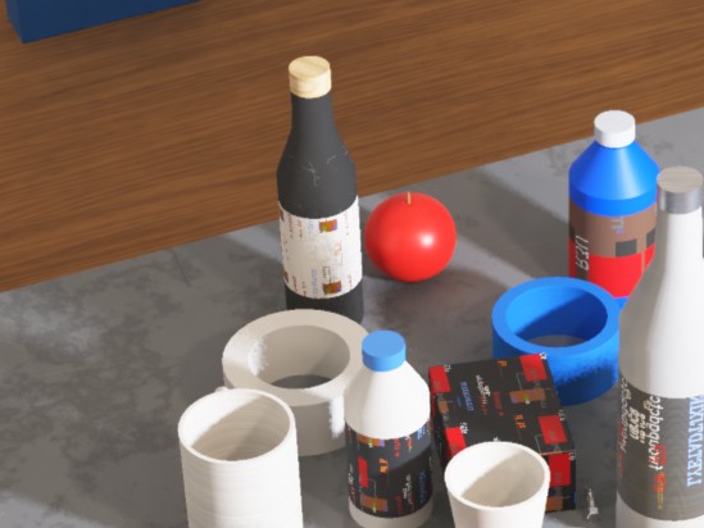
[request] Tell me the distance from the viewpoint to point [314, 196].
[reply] Close to 2.16 m.
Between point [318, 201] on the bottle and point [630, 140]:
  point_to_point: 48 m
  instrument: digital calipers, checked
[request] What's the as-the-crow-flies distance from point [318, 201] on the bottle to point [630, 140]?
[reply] About 0.24 m, going by the photo. Is 48 m a typo?
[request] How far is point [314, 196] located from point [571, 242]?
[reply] Around 0.22 m.
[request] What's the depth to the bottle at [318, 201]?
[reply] Depth: 2.16 m.
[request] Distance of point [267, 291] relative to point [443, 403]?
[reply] The distance is about 0.26 m.
